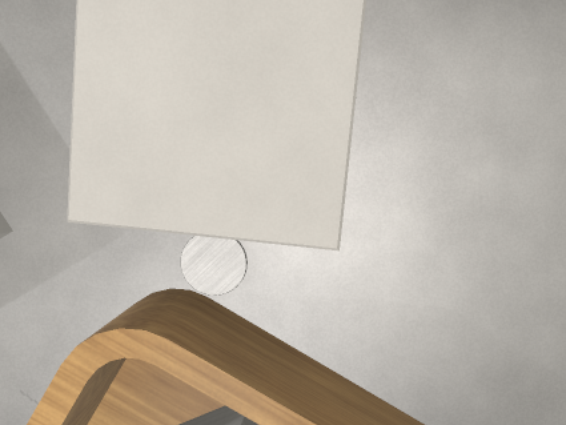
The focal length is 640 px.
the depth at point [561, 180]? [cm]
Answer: 19.9 centimetres
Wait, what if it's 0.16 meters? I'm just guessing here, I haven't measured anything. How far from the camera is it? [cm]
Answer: 19.9 centimetres
